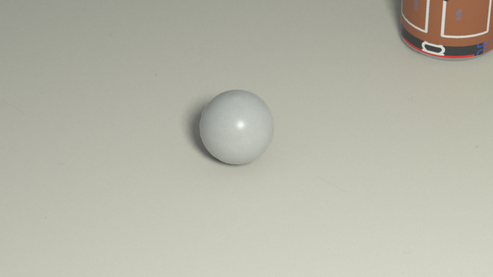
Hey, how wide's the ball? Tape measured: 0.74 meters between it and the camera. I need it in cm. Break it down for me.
Distance = 74.0 cm (from the question)
Edges: (199, 126), (274, 126)
Apparent size = 274 - 199 = 75 px
Focal length ~ 1310 px
Physical size = distance * apparent size / focal length = 74.0 * 75 / 1310 = 4.2 cm
